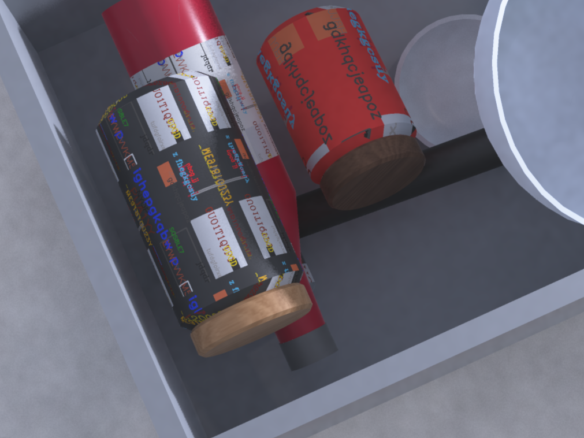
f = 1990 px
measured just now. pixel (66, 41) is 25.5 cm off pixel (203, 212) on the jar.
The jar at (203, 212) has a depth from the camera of 103.3 cm.
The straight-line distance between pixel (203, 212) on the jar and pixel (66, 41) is 25.5 cm.
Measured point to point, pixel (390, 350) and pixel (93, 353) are 18.2 cm apart.
